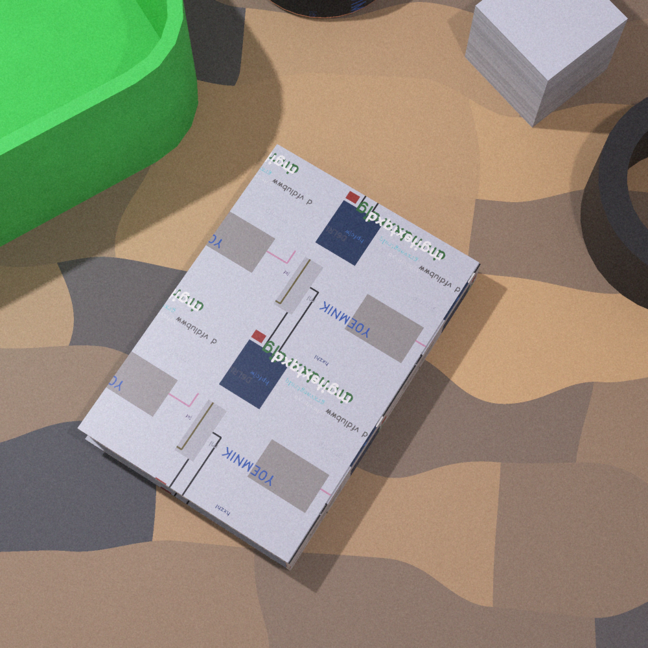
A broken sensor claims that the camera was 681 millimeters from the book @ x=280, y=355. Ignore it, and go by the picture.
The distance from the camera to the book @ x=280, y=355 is 672 millimeters.
